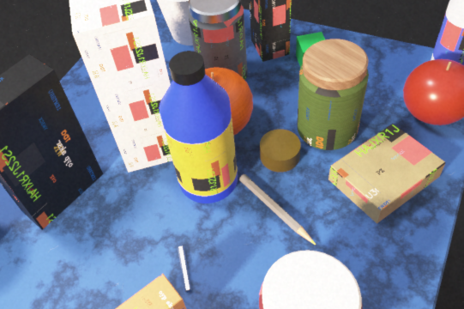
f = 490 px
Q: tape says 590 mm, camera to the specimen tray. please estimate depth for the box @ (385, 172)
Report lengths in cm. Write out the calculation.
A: True span ≈ 9.3 cm
Edge pixels: (349, 198), (420, 144)
Span in pixels = √((420 - 349)² + (198 - 144)²) = 89 px
Distance from the camera = focal length · true span / span in pixels = 490 · 9.3 / 89 = 51.2 cm
